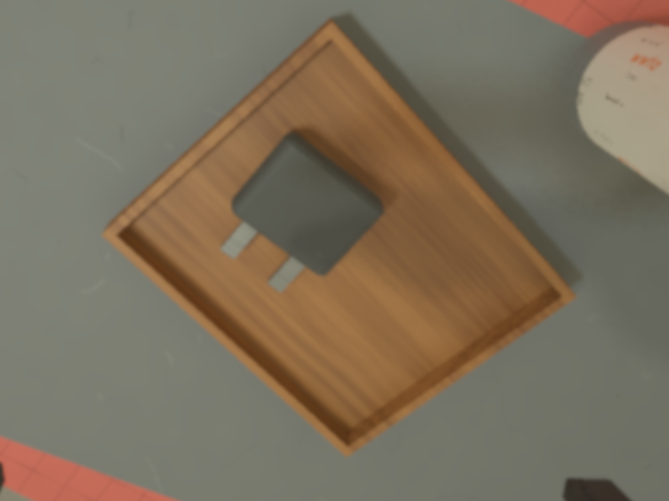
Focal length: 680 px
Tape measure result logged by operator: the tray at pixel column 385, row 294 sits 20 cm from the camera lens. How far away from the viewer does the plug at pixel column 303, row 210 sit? 17.5 cm from the camera.
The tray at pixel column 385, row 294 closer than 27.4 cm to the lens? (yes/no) Yes.
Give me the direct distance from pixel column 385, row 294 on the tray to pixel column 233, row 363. It comes to 5.2 cm.
